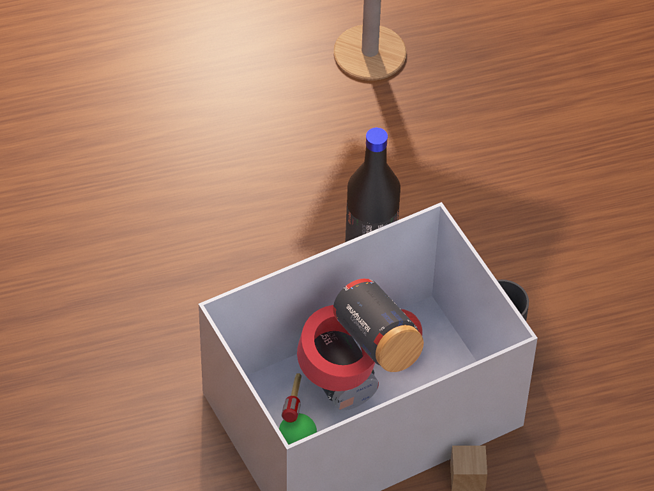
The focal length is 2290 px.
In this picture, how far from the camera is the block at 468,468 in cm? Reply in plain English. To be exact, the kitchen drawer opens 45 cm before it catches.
That's 316 cm.
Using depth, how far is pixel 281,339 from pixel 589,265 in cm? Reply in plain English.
Close to 50 cm.
